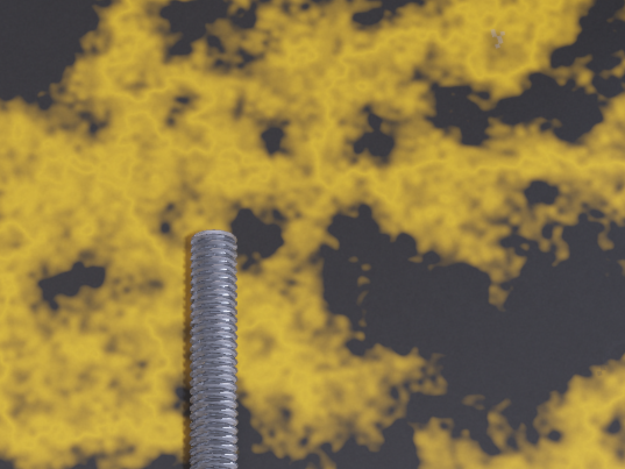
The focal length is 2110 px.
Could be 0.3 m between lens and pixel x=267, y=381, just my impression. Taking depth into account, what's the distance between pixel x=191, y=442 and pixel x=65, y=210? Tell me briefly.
0.04 m or so.
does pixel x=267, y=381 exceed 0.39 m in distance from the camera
no
